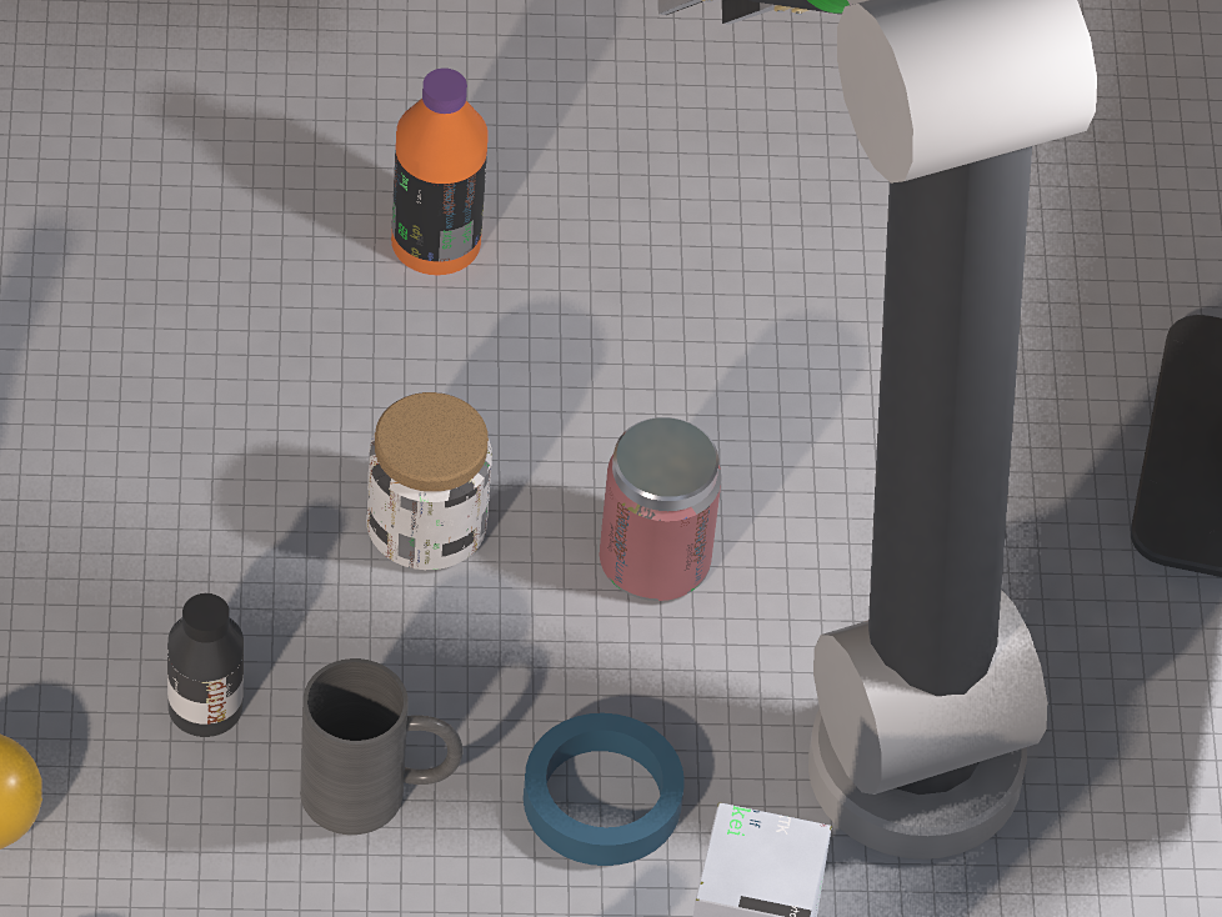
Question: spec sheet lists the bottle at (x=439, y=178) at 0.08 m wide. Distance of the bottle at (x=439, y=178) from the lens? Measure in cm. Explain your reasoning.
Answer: True span ~ 8.0 cm (given)
Endpoints: (395, 169), (485, 174)
Apparent span = sqrt((485 - 395)**2 + (174 - 169)**2) = 90 px
Focal length ~ 5640 px
Distance = focal length * true span / apparent span = 5640 * 8.0 / 90 = 501.3 cm
